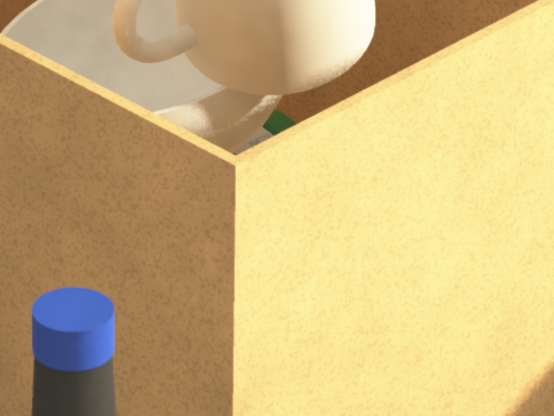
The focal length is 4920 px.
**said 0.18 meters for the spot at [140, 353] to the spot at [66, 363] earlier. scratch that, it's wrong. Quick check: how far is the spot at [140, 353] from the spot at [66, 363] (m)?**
Roughly 0.2 meters.

